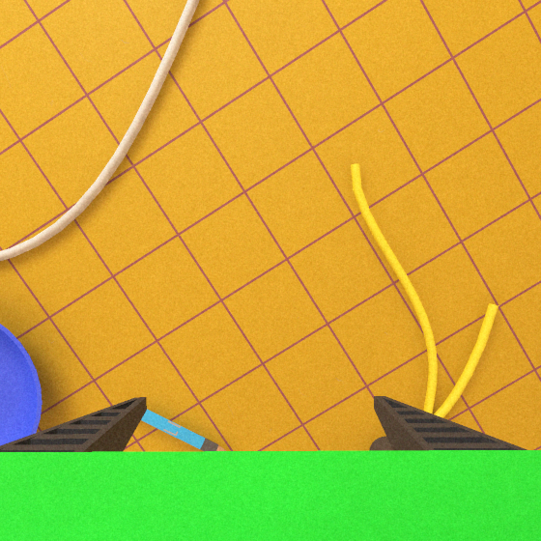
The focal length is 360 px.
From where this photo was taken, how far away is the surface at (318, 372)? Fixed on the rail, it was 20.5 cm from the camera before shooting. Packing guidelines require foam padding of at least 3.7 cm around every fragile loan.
The depth is 20.5 cm.
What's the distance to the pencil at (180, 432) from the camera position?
The depth is 20.1 cm.
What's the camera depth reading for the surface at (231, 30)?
It's 18.6 cm away.
